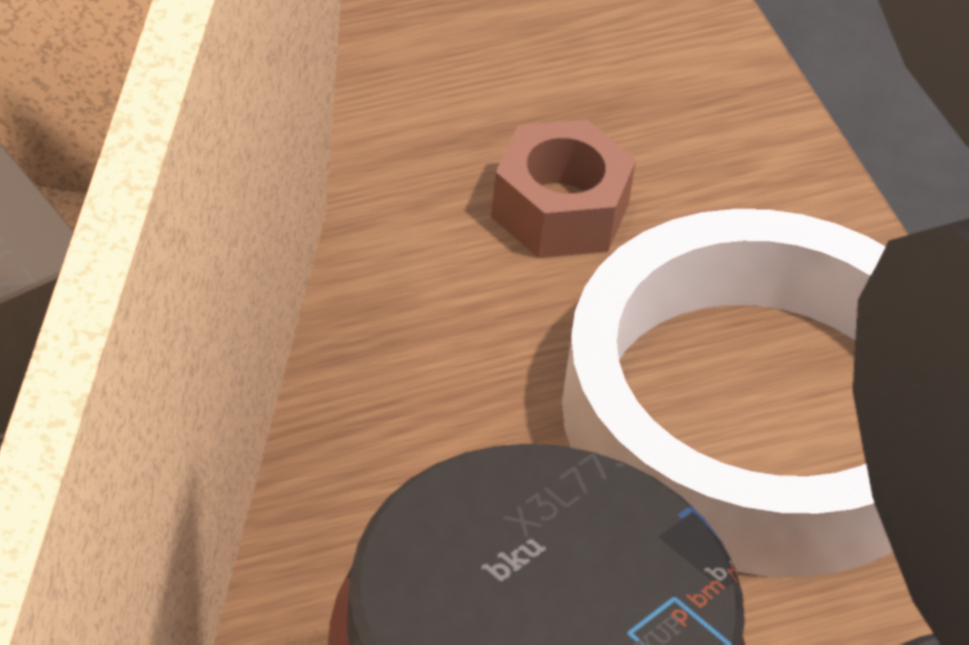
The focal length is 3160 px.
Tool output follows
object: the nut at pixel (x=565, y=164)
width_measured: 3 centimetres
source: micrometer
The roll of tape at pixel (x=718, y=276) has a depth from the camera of 70 centimetres.
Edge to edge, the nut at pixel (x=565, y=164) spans 3 centimetres.
